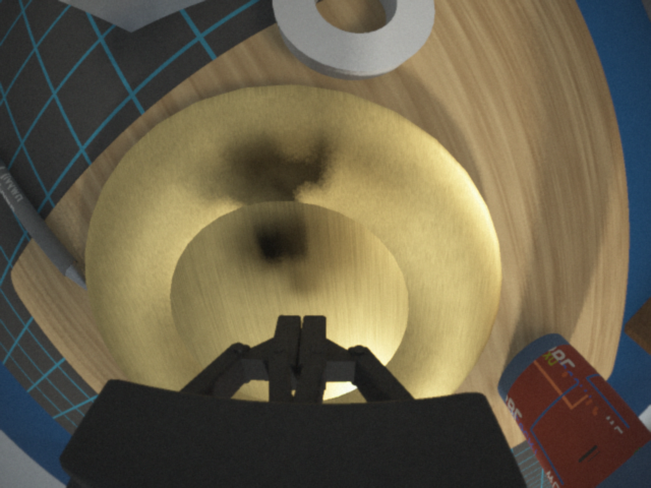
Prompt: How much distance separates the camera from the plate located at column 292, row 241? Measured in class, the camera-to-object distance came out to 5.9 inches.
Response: 5.9 inches.

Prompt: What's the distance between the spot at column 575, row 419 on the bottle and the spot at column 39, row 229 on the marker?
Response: ~14.4 inches.

